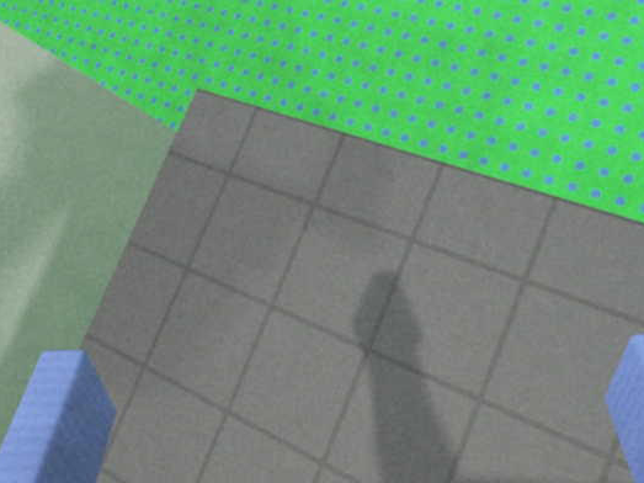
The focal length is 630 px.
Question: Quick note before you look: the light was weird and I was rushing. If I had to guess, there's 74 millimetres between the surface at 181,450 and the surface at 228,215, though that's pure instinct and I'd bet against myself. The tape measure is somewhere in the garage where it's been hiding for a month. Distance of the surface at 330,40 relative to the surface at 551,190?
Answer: Somewhere around 572 millimetres.

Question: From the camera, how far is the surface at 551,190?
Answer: About 1095 millimetres.

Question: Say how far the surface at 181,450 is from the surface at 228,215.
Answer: Looks like 98 millimetres.

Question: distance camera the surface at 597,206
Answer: It's roughly 1059 millimetres from the lens.

